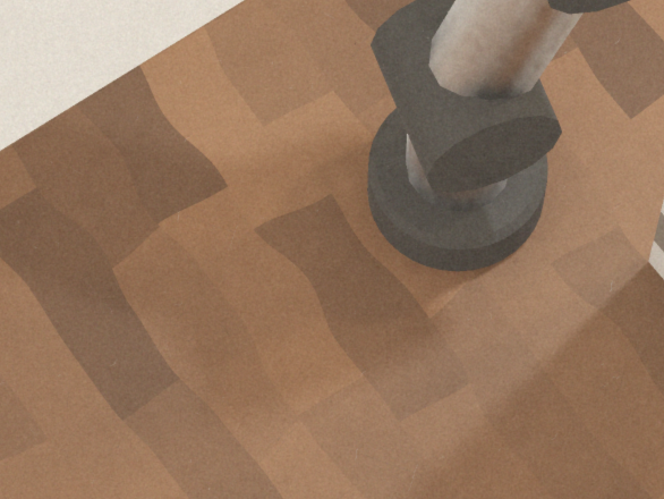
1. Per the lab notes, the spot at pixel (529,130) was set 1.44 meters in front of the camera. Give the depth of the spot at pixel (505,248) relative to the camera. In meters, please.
1.54 meters
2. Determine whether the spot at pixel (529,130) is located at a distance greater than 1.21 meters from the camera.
Yes
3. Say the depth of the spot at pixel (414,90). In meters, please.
1.44 meters
